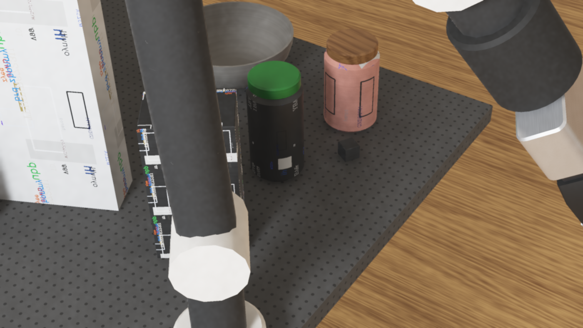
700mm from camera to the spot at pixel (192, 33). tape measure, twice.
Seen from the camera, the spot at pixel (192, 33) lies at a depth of 700mm.
